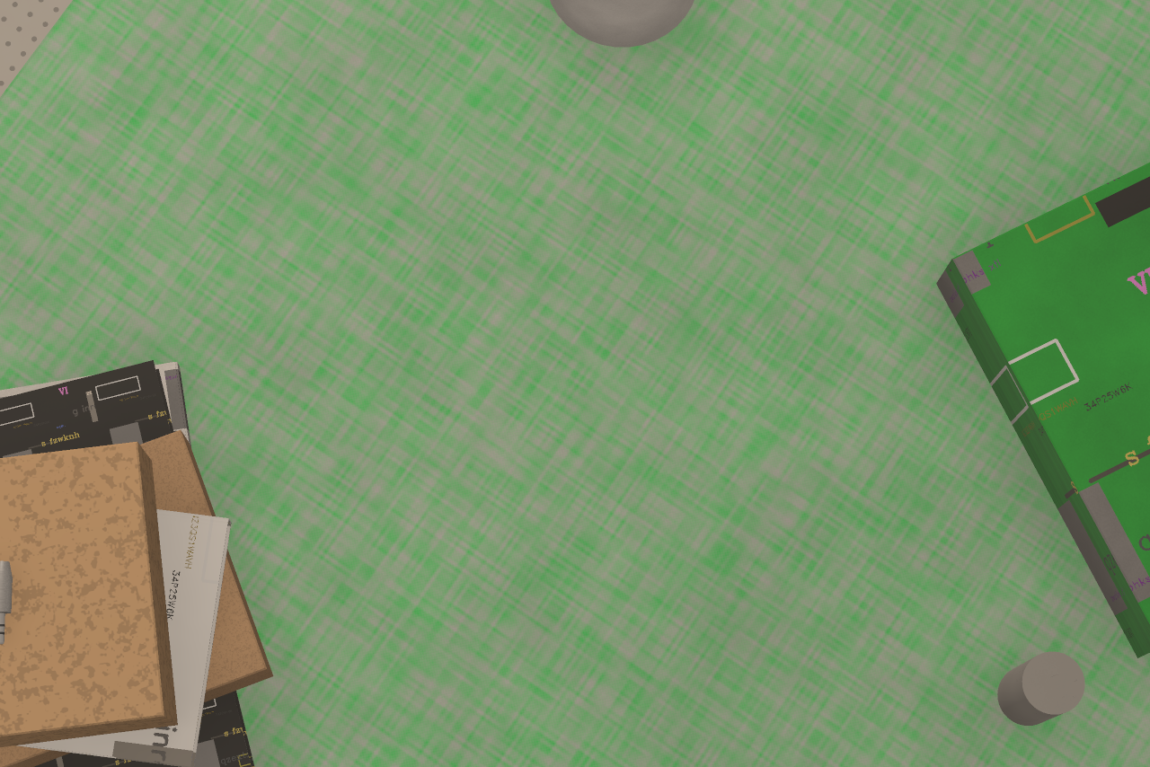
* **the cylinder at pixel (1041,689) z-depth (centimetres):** 129
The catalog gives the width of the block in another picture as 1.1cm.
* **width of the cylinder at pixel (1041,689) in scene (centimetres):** 3
